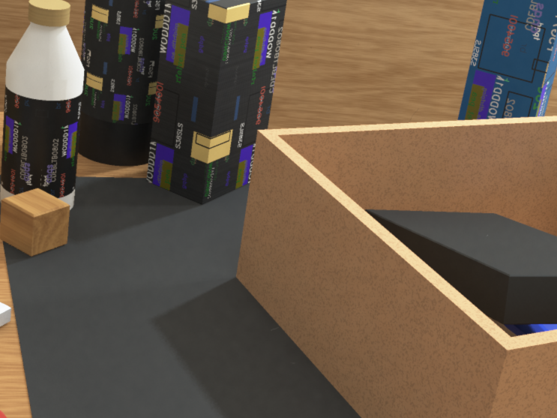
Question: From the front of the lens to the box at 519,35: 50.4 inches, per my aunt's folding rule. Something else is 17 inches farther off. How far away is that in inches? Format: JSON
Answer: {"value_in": 67.4}

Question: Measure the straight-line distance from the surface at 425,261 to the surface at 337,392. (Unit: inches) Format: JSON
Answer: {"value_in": 4.7}

